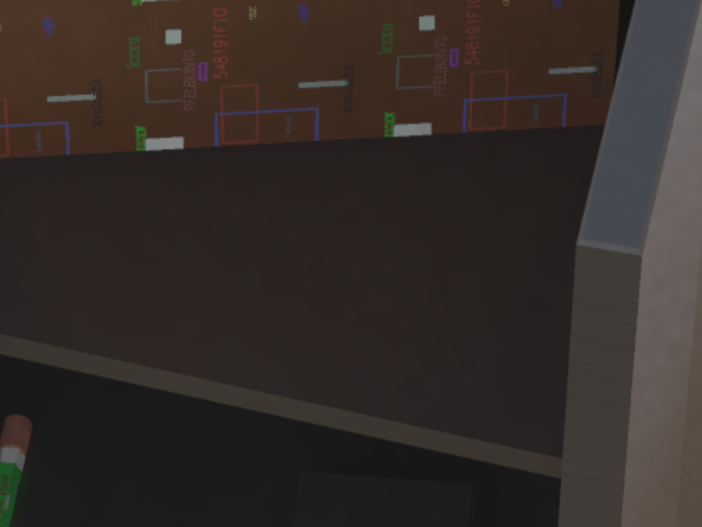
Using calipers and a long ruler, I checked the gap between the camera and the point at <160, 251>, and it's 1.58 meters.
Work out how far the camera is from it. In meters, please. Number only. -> 1.58
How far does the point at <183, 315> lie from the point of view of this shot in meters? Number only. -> 1.57
